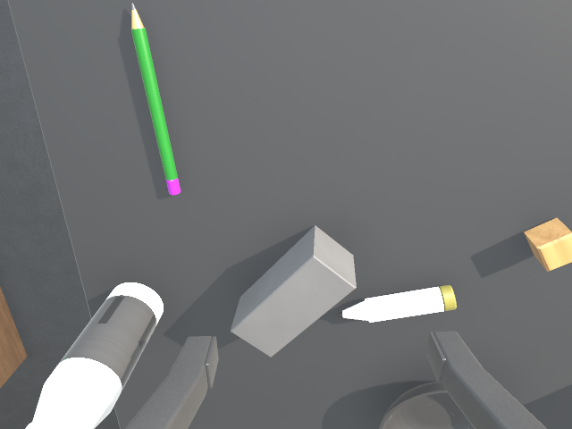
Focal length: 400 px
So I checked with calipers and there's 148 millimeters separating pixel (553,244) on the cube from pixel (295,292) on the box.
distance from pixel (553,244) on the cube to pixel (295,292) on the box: 148 millimeters
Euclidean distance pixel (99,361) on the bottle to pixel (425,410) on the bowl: 246 millimeters
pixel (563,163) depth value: 216 millimeters
